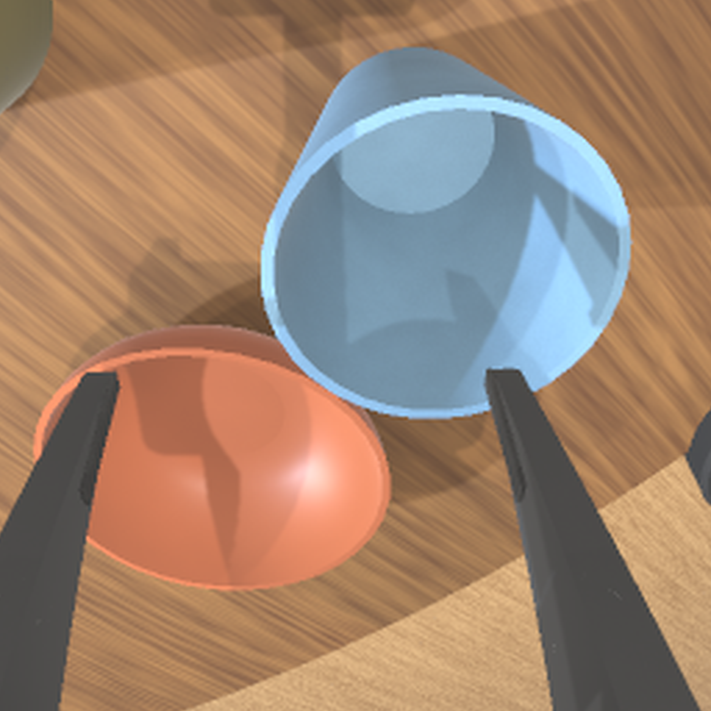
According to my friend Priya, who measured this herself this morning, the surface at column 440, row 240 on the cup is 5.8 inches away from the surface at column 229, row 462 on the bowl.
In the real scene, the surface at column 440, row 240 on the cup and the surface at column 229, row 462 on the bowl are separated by 5.8 inches, point to point.
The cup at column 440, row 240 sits 9.6 inches from the camera.
